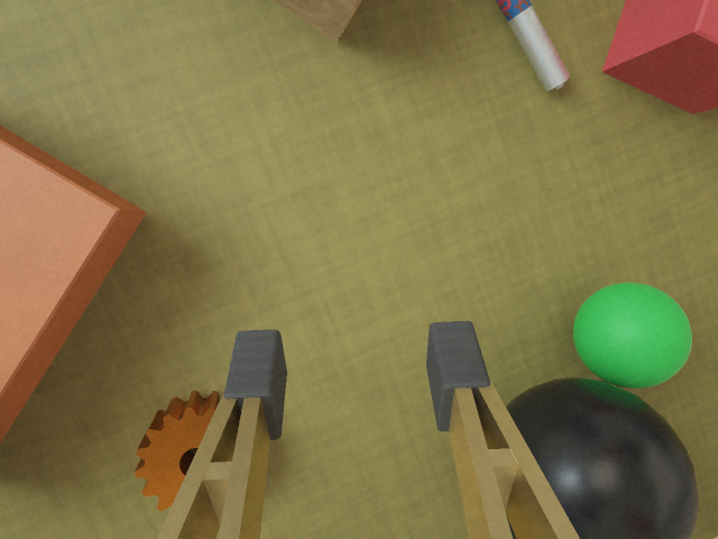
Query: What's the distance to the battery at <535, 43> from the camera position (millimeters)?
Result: It's about 206 mm away.
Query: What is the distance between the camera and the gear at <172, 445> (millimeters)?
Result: The depth is 182 mm.
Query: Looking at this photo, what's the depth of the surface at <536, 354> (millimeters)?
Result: It's 229 mm away.
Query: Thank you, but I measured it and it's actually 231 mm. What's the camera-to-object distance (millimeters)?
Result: 231 mm from the camera.
